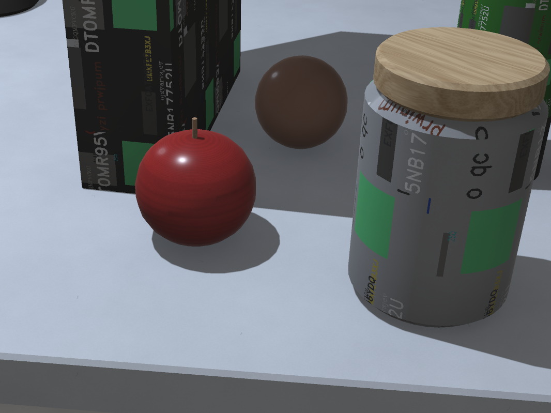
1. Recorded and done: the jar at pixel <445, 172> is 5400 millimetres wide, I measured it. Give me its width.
5400 millimetres can't be right. It looks like about 71 millimetres.
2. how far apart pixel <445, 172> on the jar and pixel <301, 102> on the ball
about 169 millimetres
